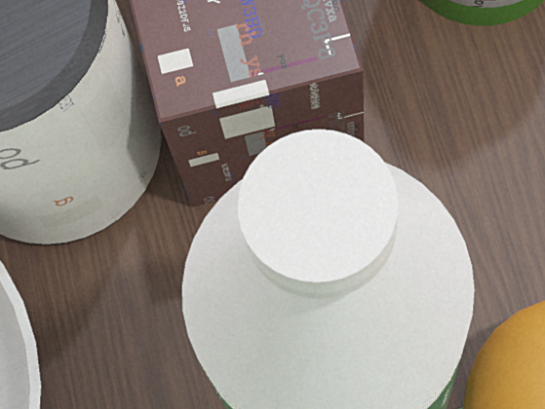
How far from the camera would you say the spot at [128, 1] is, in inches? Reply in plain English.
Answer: The distance from the camera to the spot at [128, 1] is 19.8 in.
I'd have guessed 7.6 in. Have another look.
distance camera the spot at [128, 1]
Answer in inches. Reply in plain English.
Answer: The depth of the spot at [128, 1] is 19.8 in.
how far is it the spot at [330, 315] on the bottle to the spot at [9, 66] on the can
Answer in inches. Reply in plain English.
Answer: Measured point to point, the spot at [330, 315] on the bottle and the spot at [9, 66] on the can are 5.6 in apart.
